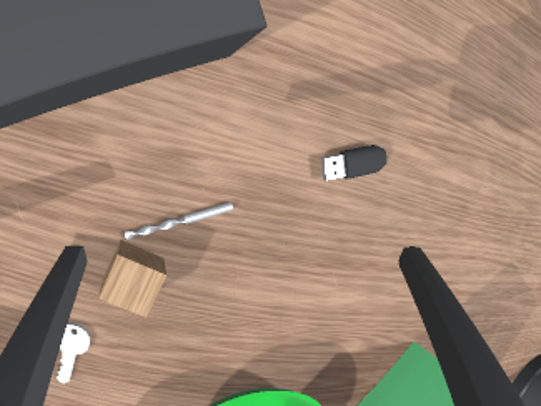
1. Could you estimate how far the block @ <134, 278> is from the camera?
162mm
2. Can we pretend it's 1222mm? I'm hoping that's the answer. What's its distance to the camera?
162mm
